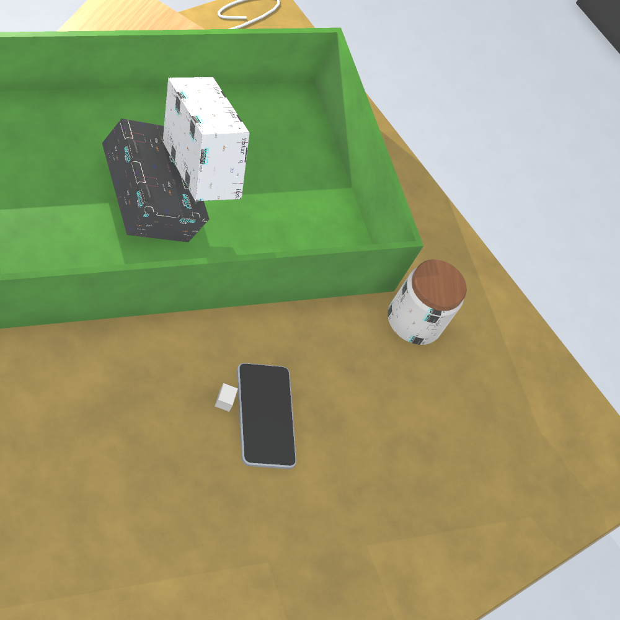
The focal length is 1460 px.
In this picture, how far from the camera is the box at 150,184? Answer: Roughly 2 m.
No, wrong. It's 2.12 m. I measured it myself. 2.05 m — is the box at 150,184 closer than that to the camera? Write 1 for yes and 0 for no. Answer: 0
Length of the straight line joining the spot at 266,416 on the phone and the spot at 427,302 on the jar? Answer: Roughly 0.29 m.
